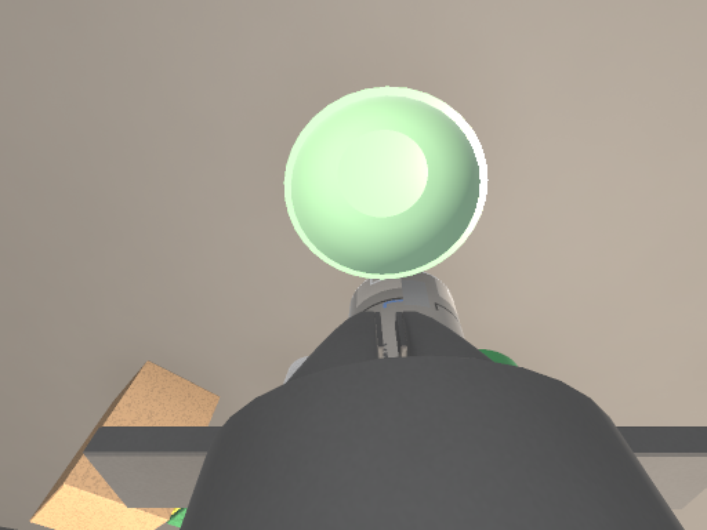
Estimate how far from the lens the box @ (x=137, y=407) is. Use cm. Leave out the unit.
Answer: 24.1
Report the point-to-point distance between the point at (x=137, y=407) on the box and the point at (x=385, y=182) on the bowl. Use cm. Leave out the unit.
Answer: 22.7
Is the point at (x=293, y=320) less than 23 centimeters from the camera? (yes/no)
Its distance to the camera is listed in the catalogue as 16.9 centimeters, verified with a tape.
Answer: Yes
